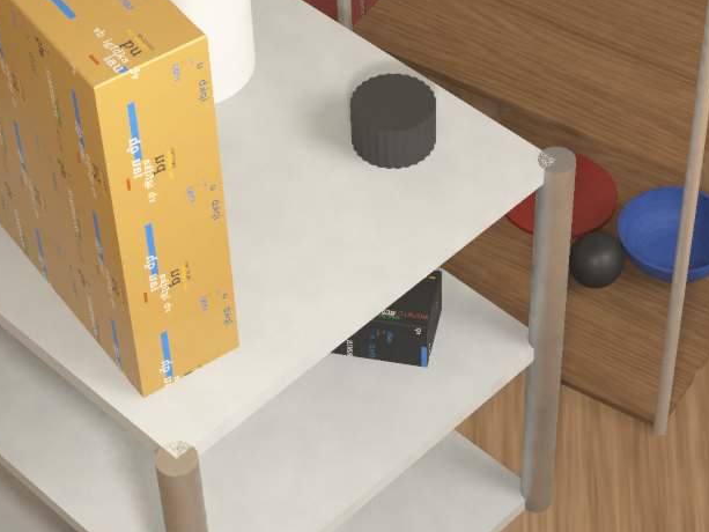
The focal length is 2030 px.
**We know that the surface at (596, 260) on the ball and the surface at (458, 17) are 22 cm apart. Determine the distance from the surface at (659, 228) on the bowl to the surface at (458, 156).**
40.1 cm

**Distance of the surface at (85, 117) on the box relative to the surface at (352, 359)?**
36.5 cm

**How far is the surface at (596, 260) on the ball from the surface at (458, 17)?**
22 cm

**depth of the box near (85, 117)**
85.7 cm

